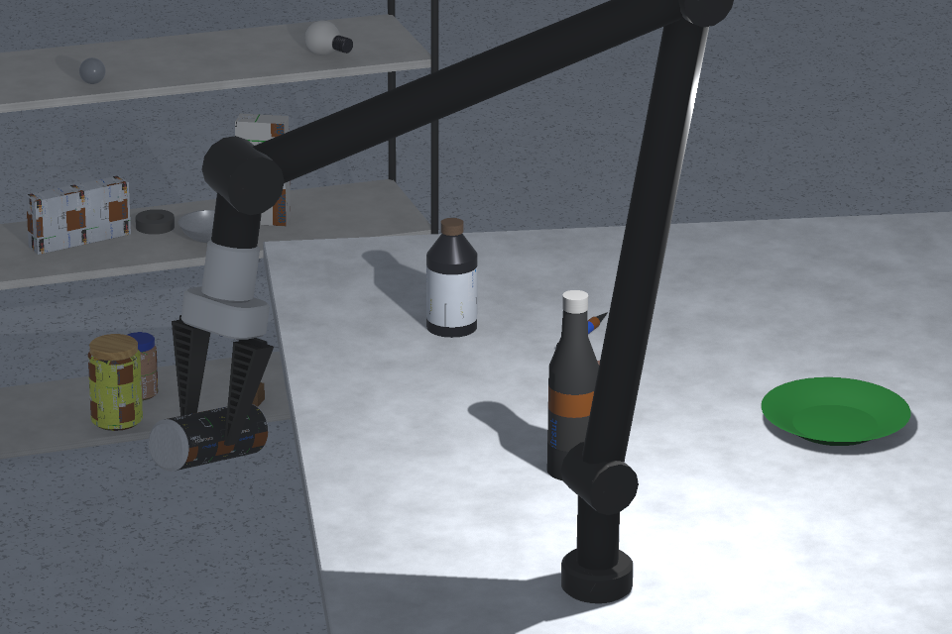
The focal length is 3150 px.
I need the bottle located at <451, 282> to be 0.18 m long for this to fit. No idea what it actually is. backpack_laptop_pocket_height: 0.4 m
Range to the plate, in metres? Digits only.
3.94
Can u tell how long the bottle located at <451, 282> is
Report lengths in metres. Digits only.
0.16
